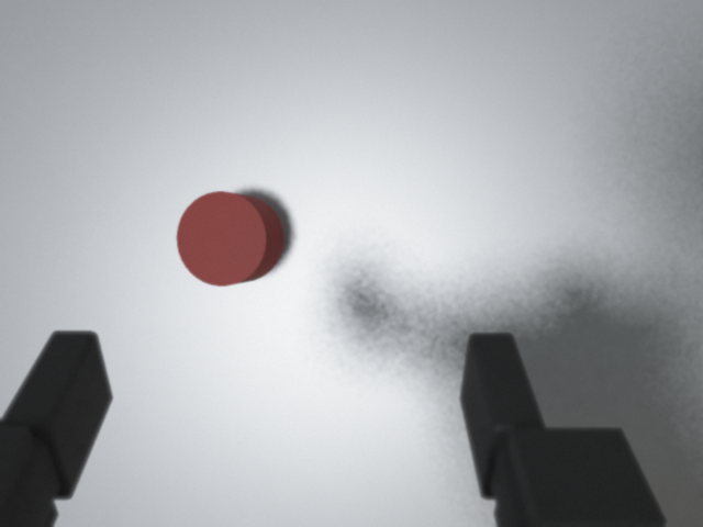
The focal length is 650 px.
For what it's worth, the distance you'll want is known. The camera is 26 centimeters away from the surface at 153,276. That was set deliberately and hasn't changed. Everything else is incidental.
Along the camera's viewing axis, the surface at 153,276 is 26 centimeters out.
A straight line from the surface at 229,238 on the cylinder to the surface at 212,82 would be 6.5 centimeters long.
